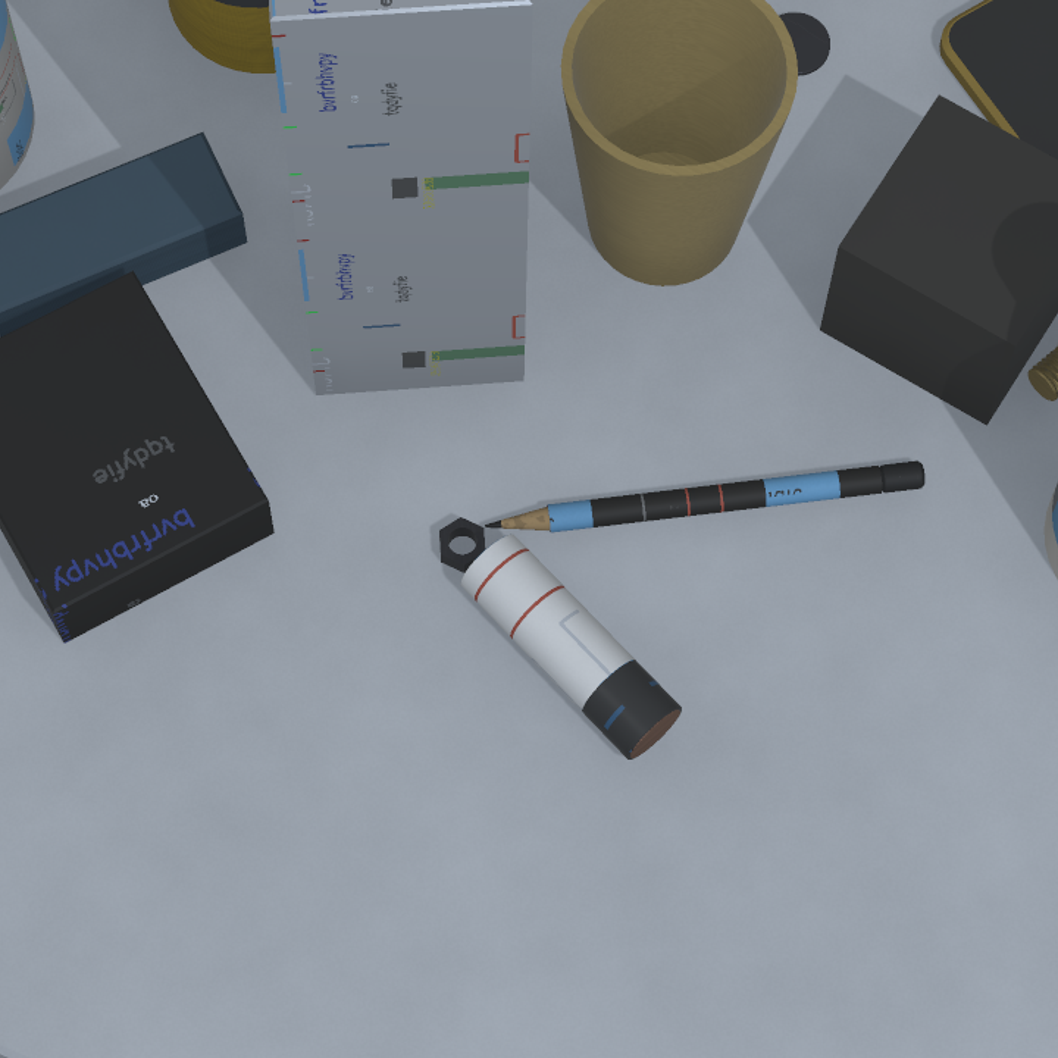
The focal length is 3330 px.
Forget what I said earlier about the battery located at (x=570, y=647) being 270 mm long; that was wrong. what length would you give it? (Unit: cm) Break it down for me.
Depth ≈ 92.8 cm
Edges: (481, 554), (660, 739)
Size in pixels = √((660 − 481)² + (739 − 554)²) = 257 px
True size = depth × size in pixels / focal length = 92.8 × 257 / 3330 = 7.2 cm
